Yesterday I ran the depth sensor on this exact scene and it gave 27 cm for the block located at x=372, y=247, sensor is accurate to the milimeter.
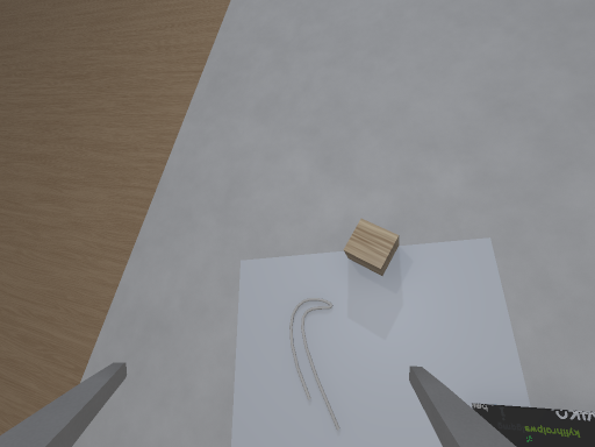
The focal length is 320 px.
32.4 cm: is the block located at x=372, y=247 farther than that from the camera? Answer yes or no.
No.

